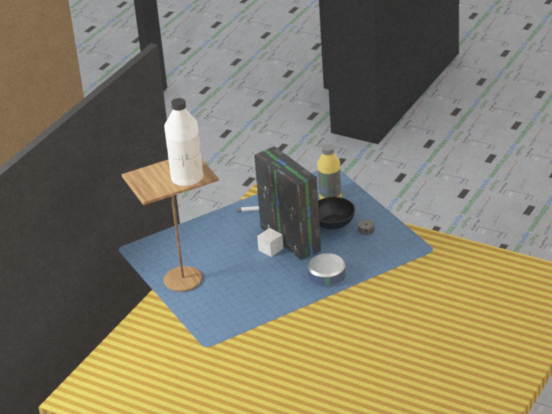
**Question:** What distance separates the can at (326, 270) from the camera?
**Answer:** Approx. 3.34 m

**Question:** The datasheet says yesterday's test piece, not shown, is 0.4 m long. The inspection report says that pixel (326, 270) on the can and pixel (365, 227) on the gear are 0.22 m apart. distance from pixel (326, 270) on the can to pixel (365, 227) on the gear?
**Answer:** 0.22 m

